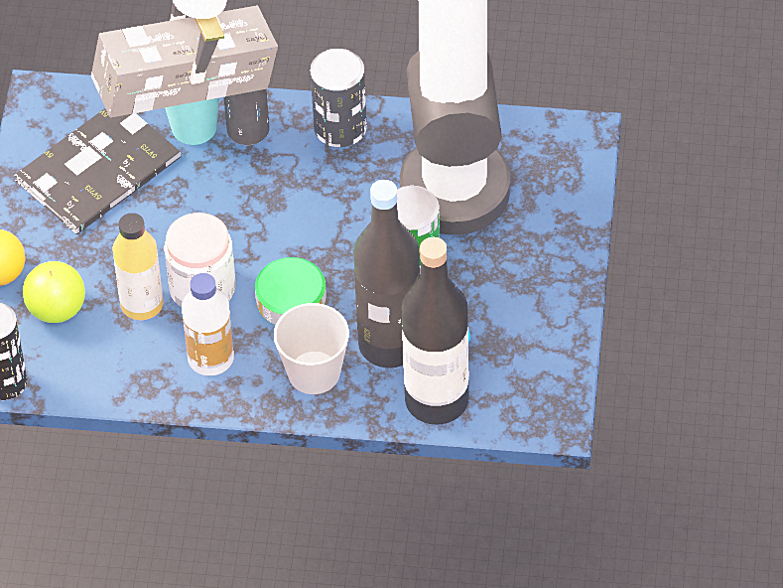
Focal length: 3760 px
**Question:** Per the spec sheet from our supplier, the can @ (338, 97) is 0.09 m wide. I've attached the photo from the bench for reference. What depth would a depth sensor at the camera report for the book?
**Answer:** 6.49 m.

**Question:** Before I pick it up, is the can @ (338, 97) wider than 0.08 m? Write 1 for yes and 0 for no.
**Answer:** 1

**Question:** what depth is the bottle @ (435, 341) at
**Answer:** Depth: 6 m.

